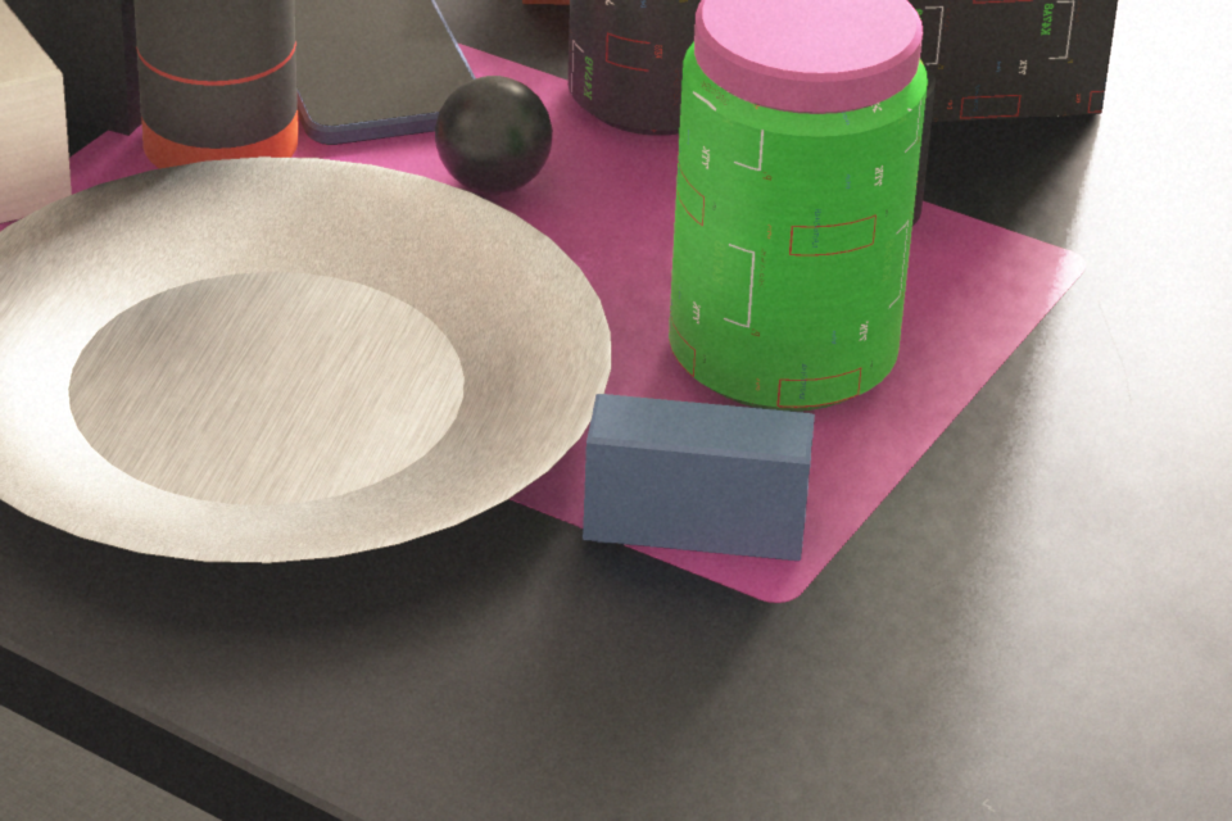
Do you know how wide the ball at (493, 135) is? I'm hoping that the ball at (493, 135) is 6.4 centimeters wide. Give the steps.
Depth ≈ 118.1 cm
Edge pixels: (435, 134), (552, 134)
Size in pixels = 552 - 435 = 117 px
Focal length ≈ 3290 px
Real size = depth * size in pixels / focal length = 118.1 * 117 / 3290 = 4.2 cm
